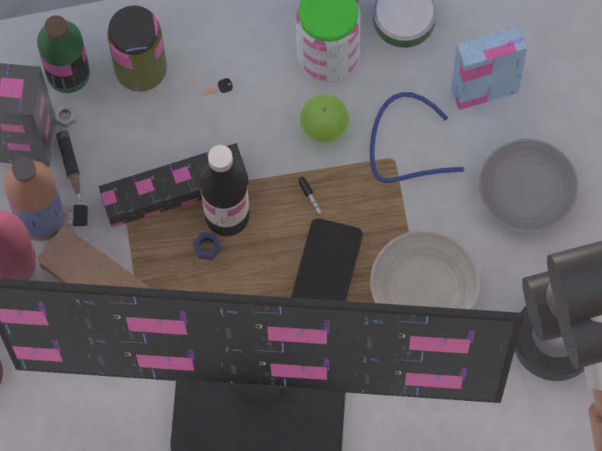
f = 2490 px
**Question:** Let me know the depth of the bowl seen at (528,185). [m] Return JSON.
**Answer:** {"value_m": 3.3}

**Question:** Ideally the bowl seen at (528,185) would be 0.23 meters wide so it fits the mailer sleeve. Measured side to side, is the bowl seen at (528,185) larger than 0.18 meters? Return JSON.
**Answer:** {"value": false}

